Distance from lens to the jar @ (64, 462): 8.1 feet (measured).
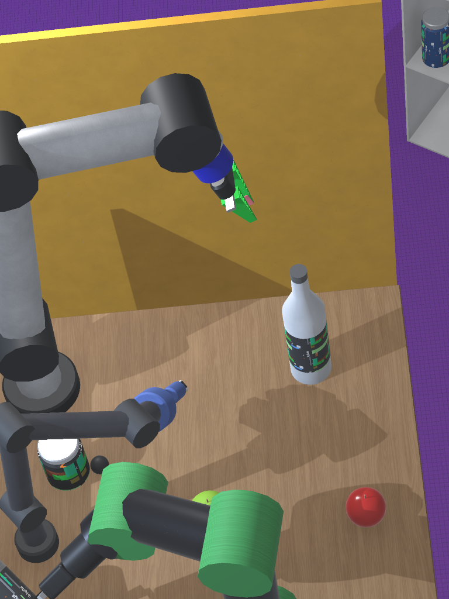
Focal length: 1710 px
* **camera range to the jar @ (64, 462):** 8.1 feet
